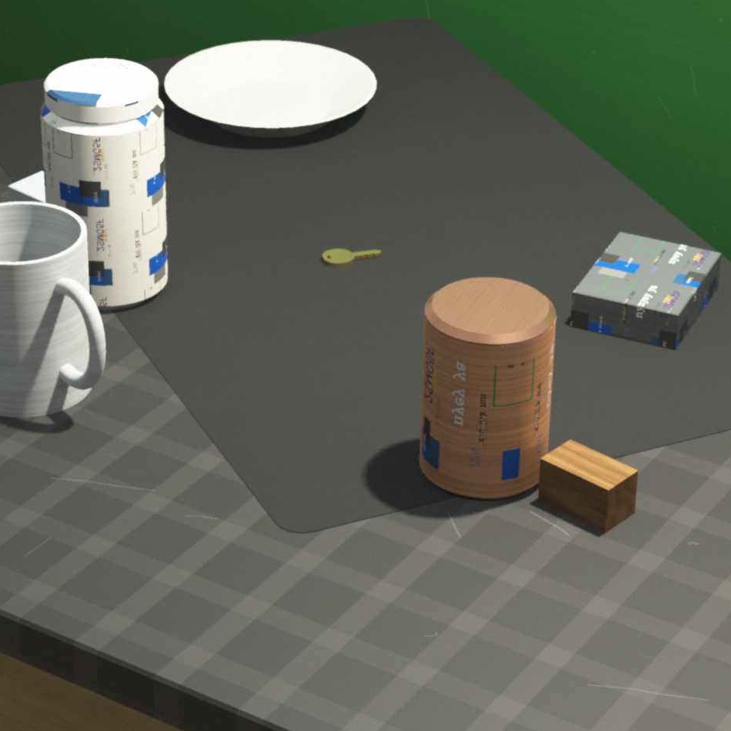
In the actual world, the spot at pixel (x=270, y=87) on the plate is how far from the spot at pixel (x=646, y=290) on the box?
about 0.44 m

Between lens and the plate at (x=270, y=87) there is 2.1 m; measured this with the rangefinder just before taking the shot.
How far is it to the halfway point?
1.05 m

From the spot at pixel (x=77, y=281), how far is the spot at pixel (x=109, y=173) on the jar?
about 0.12 m

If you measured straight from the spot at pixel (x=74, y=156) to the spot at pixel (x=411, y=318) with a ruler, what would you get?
about 0.26 m

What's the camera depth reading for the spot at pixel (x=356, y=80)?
about 2.08 m

